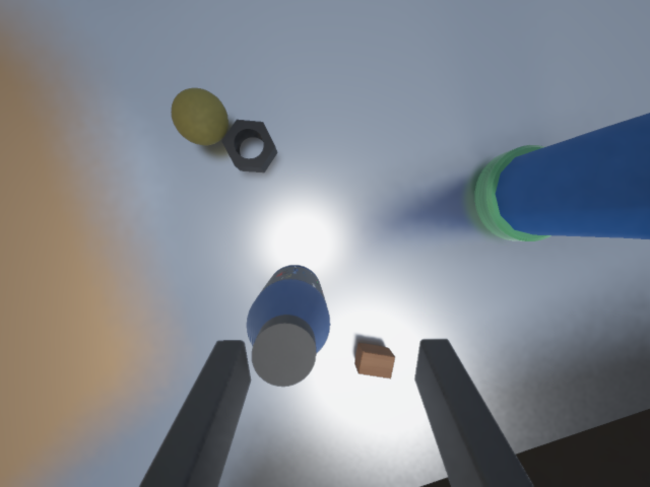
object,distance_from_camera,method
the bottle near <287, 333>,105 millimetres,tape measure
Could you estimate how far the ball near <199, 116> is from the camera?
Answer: 172 millimetres from the camera.
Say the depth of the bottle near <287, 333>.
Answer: Depth: 105 millimetres.
